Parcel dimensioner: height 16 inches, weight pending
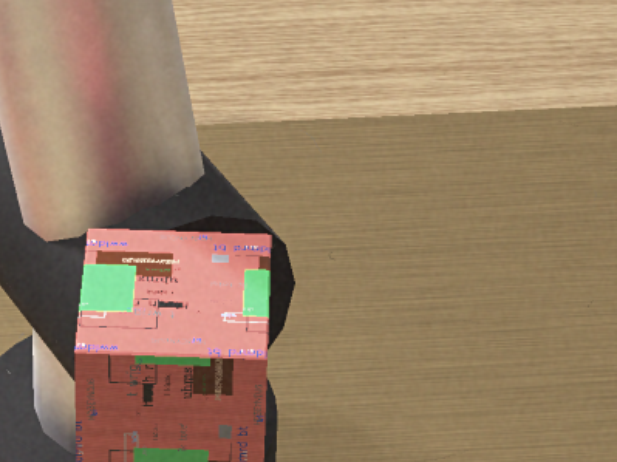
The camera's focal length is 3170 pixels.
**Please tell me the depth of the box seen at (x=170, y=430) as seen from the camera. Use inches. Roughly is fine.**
46 inches

